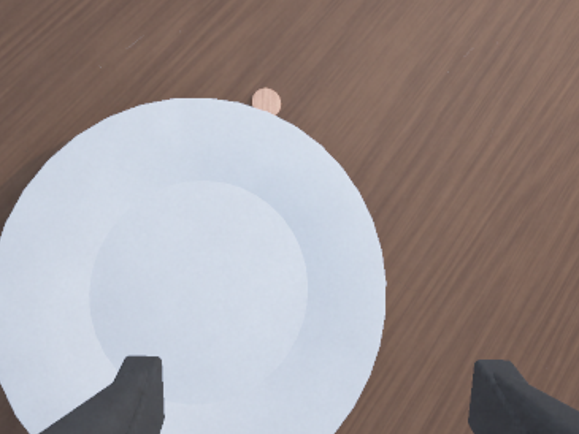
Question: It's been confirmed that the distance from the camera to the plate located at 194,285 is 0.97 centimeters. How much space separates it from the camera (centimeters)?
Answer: 0.97 centimeters can't be right. It looks like about 31.7 centimeters.

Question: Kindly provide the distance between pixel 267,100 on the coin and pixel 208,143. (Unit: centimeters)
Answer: approx. 5.4 centimeters

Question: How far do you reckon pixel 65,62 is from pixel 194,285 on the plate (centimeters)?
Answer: approx. 15.7 centimeters

